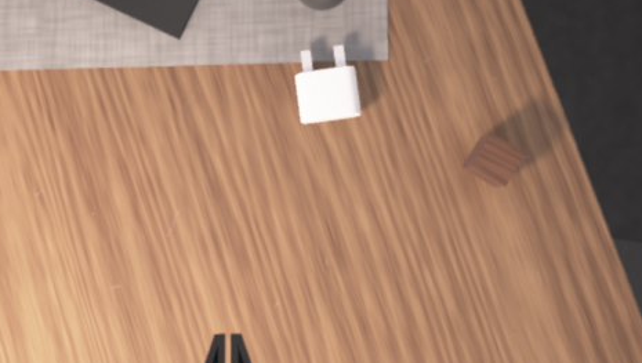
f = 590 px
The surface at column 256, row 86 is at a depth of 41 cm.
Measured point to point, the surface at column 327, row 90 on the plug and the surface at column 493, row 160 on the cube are 11.1 cm apart.
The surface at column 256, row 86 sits 41 cm from the camera.
